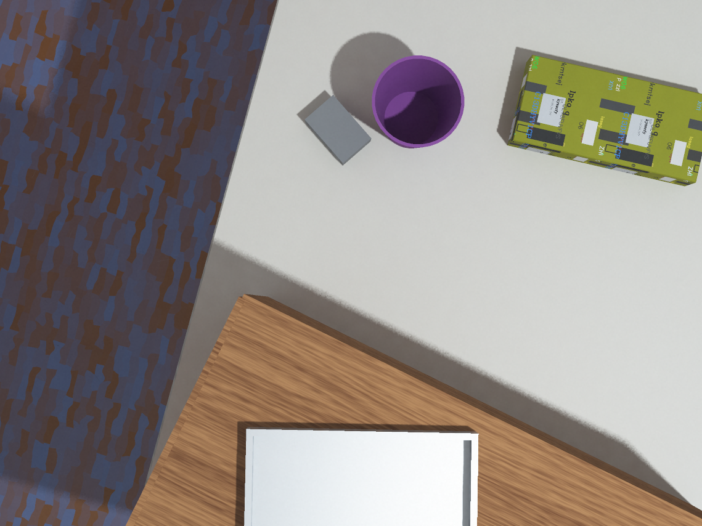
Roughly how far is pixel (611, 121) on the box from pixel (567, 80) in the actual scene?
0.059 meters.
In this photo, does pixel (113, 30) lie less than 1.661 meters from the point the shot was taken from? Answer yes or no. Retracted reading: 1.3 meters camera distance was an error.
No.
